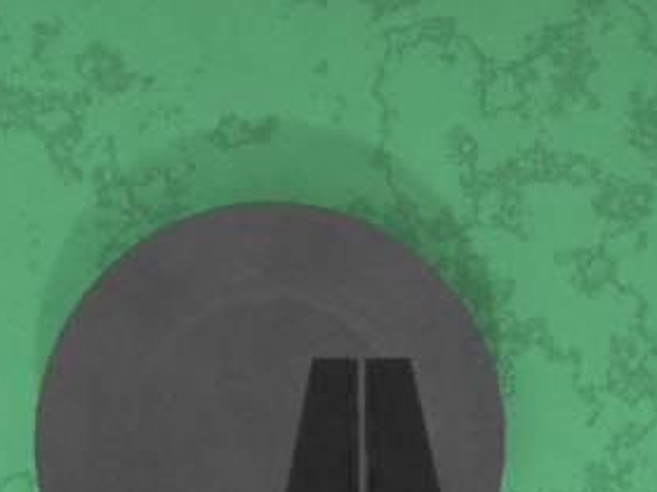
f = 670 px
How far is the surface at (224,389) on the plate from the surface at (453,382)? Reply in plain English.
Between the surface at (224,389) on the plate and the surface at (453,382), the distance is 12.8 centimetres.
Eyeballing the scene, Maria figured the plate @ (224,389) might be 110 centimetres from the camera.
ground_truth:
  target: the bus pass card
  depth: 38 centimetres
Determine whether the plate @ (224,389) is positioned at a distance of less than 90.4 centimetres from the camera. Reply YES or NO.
YES.
